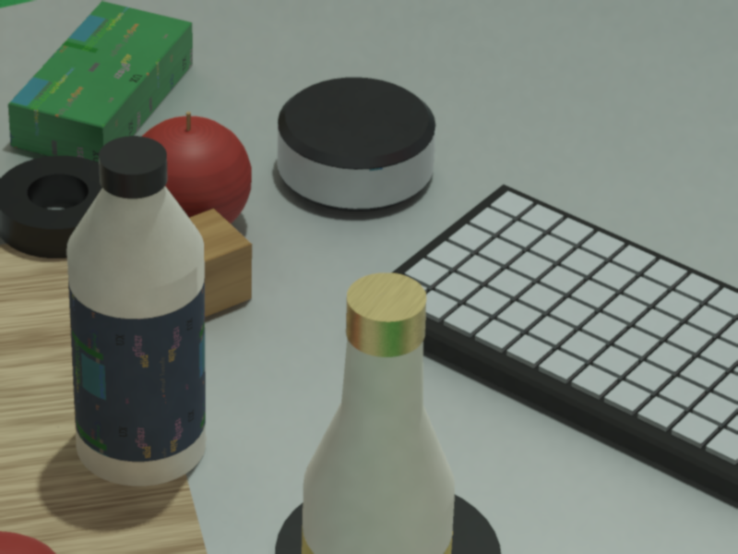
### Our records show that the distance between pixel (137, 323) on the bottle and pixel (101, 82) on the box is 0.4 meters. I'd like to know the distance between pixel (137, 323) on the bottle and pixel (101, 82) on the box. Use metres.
0.4 meters.

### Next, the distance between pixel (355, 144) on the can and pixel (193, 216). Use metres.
About 0.14 meters.

